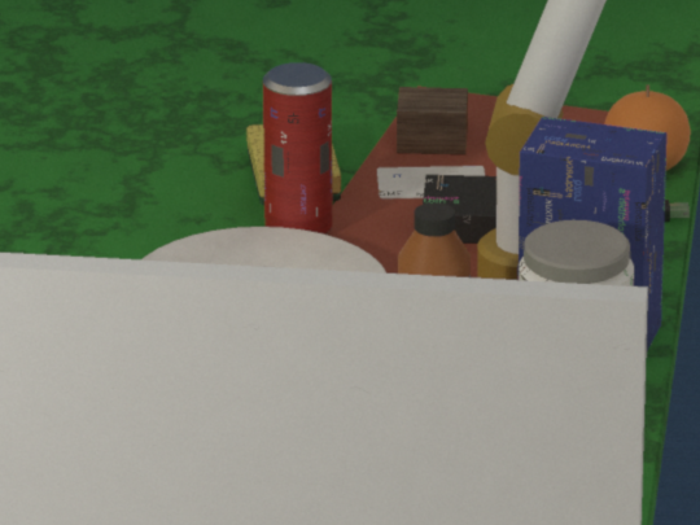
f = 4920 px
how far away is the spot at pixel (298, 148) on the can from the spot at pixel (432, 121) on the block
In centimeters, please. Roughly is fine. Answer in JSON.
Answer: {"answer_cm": 20}
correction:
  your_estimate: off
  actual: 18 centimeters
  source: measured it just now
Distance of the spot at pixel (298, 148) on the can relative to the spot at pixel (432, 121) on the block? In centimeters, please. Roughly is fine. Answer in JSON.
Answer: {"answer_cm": 18}
